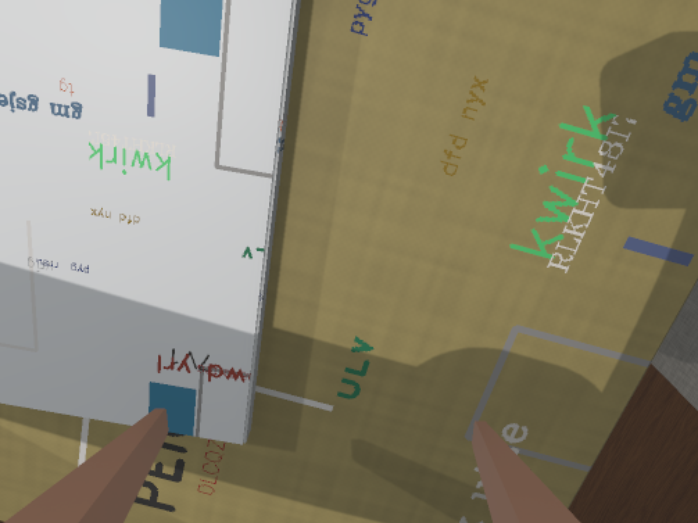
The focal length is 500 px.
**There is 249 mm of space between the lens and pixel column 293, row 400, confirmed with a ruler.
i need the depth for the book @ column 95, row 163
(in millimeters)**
Along the camera's viewing axis, the book @ column 95, row 163 is 200 mm out.

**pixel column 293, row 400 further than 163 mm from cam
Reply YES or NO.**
YES.

